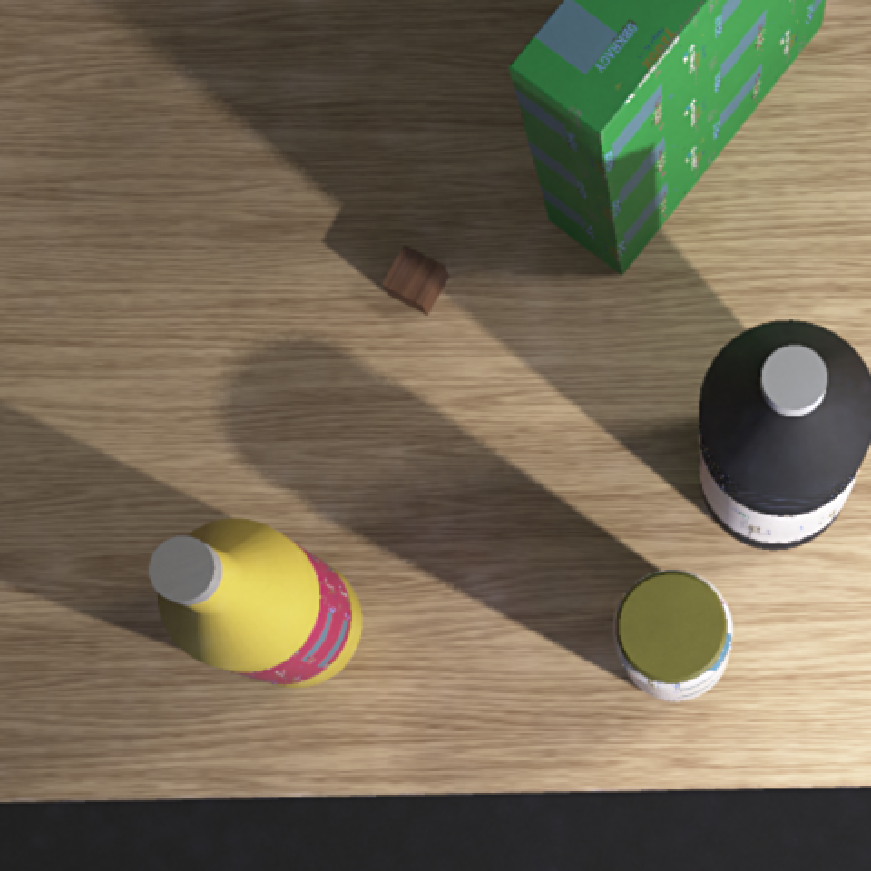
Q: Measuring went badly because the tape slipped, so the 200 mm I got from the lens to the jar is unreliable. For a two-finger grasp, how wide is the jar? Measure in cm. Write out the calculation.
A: Depth ≈ 119.4 cm
Edge pixels: (612, 635), (730, 635)
Size in the image = 730 - 612 = 118 px
Focal length ≈ 2310 px
True size = depth · size in the image / focal length = 119.4 · 118 / 2310 = 6.1 cm
